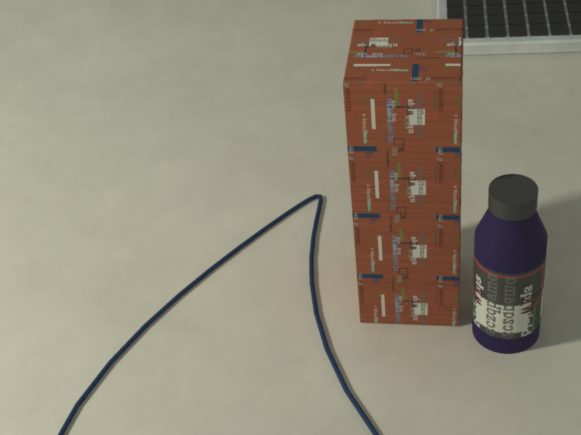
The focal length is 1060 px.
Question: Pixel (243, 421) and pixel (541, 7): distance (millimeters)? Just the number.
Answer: 541

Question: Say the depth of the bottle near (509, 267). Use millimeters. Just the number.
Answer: 664

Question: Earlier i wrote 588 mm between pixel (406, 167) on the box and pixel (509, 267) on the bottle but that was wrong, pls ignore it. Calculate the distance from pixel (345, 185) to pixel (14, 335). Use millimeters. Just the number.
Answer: 287

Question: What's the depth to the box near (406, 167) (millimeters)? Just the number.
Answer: 653

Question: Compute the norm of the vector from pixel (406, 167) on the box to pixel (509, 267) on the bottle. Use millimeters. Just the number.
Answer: 91

